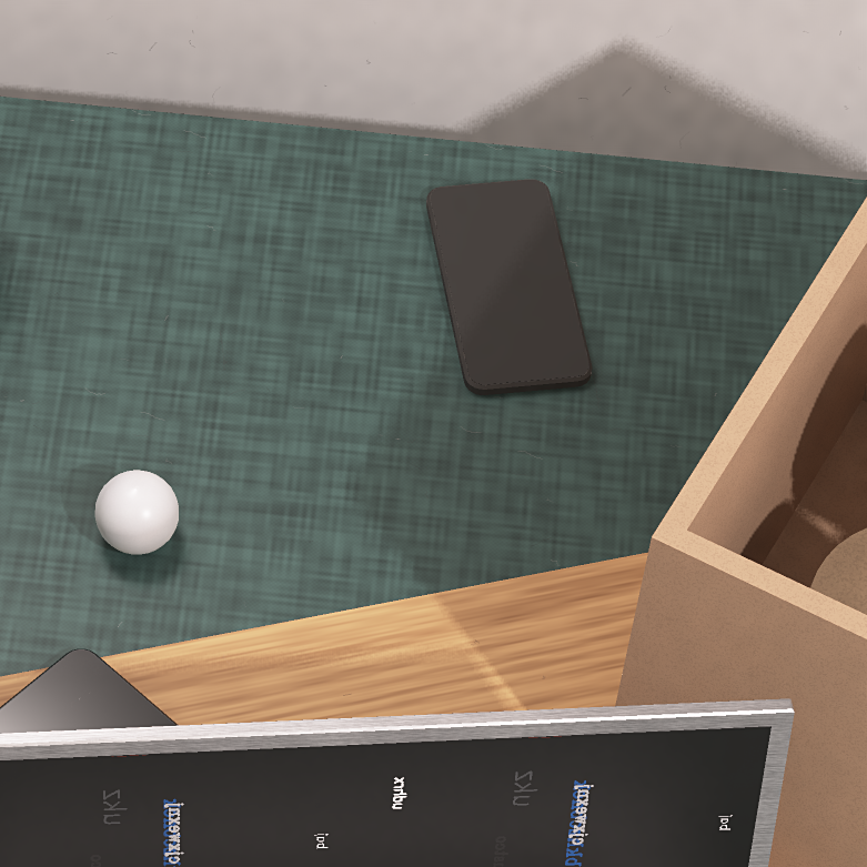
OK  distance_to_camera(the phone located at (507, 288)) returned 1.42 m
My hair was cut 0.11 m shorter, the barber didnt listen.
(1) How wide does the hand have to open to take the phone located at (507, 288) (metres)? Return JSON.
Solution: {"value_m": 0.05}
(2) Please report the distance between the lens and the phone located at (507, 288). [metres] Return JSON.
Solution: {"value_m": 1.42}
